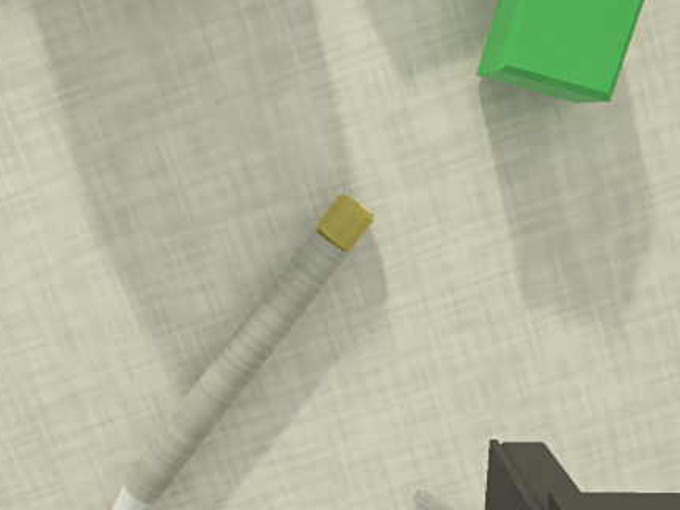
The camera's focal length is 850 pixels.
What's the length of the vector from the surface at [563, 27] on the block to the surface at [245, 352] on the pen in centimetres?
10.4 centimetres.
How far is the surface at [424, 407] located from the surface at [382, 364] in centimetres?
1.7 centimetres.
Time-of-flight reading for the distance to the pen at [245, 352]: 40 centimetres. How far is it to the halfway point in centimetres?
20 centimetres.
